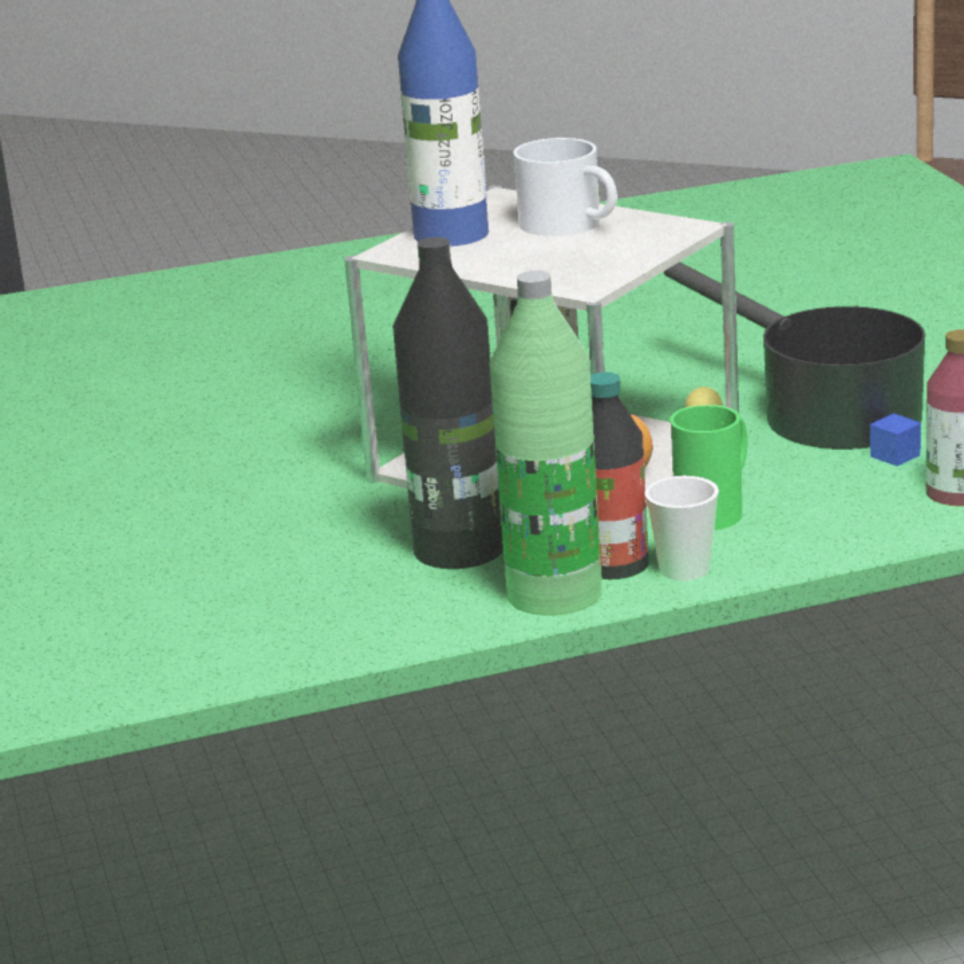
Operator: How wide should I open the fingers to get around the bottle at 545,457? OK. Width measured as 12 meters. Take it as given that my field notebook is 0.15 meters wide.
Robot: I think there's been a mix-up: it looks like 0.09 meters, not 12 meters.
